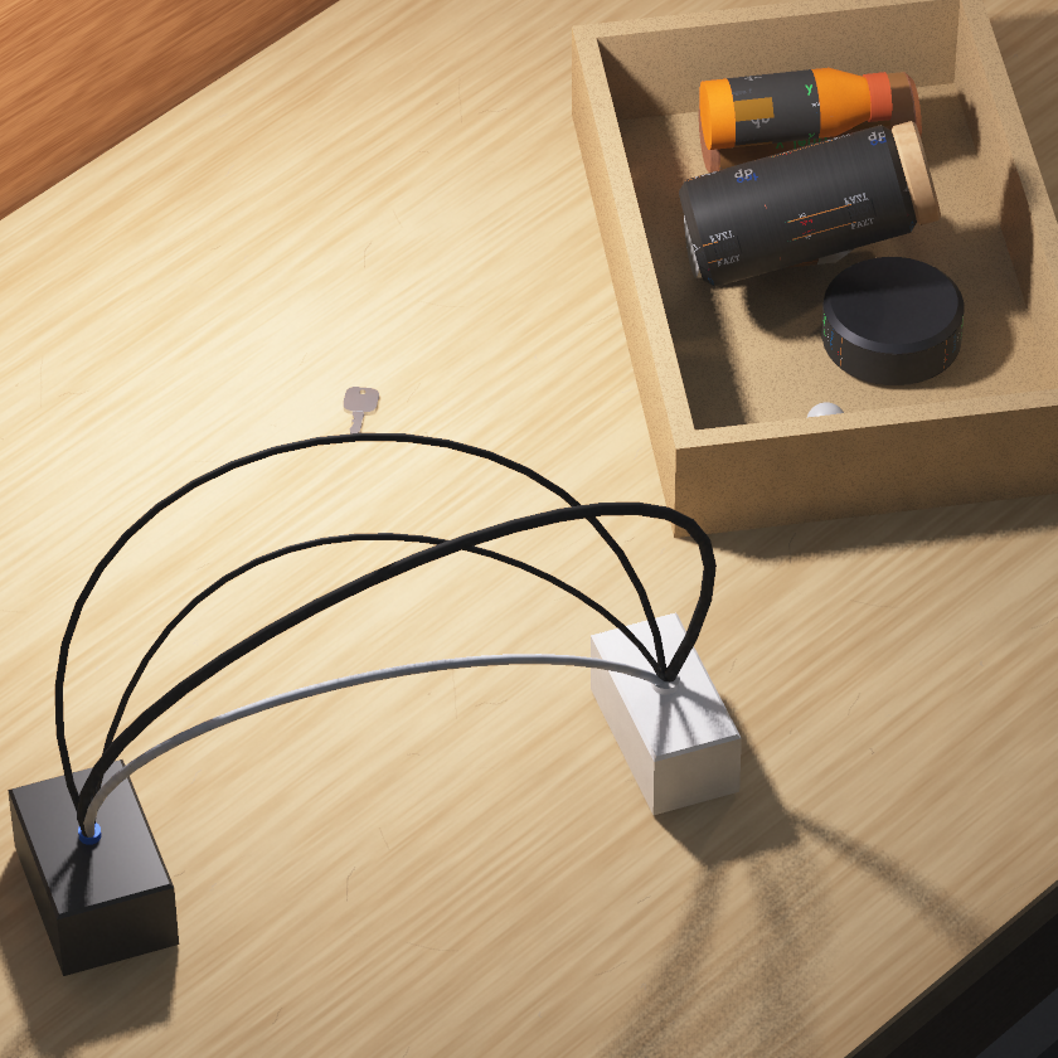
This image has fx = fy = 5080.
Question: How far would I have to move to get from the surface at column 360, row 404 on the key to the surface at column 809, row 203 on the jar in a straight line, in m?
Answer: roughly 0.3 m

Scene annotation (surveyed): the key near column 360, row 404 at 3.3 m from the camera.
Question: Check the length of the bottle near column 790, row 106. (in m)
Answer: 0.13 m.

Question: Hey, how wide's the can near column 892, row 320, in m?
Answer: 0.09 m

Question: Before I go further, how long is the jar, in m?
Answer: 0.16 m.

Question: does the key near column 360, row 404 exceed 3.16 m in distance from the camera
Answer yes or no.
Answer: Yes

